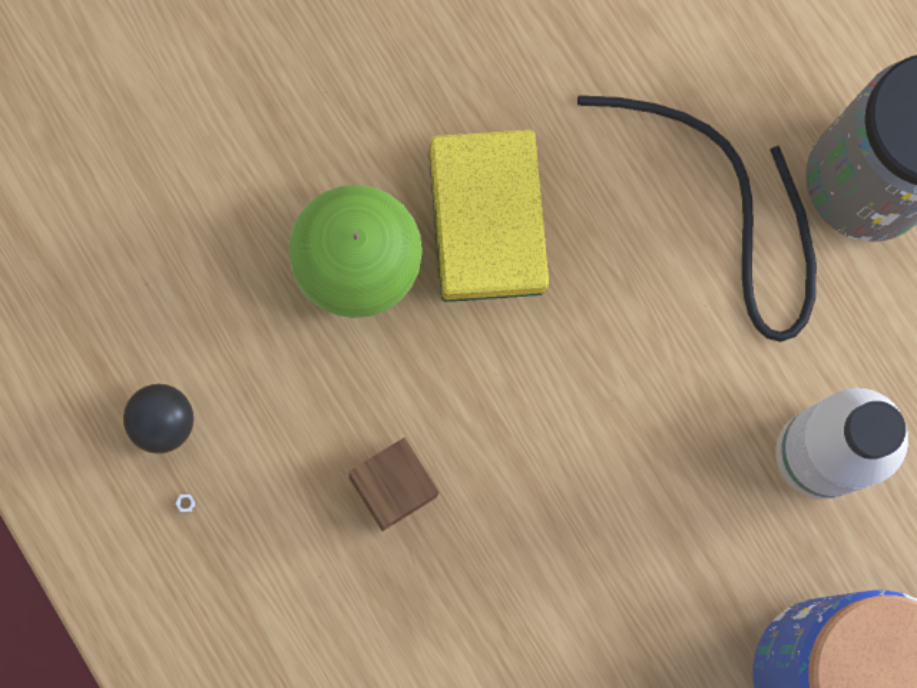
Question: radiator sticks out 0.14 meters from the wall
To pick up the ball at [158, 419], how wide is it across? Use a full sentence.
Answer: In reality, the ball at [158, 419] is 0.038 meters wide.

